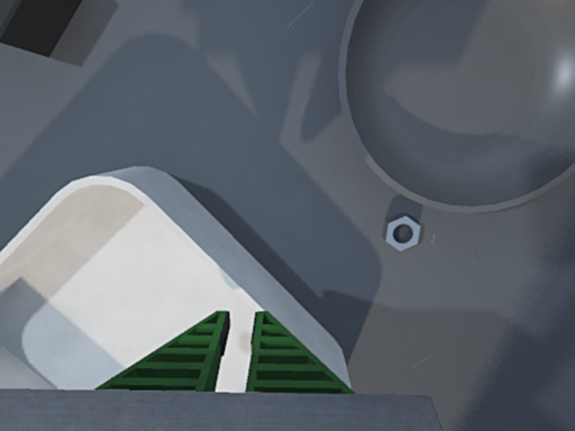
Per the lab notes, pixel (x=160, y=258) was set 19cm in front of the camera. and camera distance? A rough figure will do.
19cm.
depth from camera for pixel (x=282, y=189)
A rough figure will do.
Approx. 18cm.
